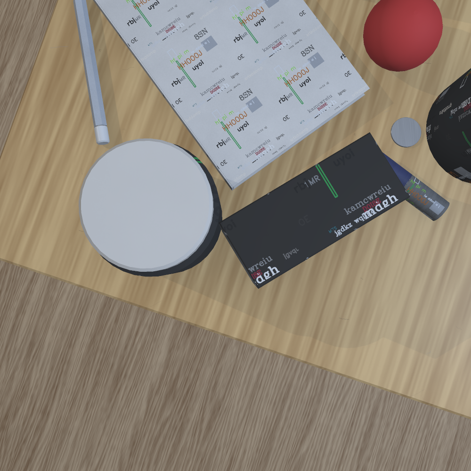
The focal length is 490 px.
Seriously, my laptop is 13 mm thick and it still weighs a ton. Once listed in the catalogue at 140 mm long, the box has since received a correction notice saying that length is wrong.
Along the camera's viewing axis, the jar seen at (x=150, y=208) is 291 mm out.
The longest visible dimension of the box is 109 mm.
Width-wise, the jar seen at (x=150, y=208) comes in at 85 mm.
